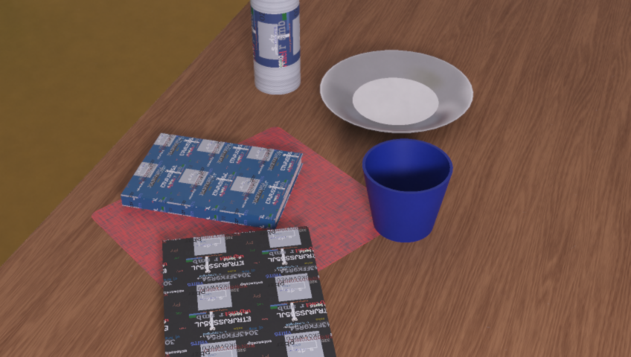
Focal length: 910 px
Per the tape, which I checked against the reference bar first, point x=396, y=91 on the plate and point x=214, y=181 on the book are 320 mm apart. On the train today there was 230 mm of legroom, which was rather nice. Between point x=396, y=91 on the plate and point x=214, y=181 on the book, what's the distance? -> 320 mm
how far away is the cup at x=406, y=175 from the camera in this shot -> 1076 mm
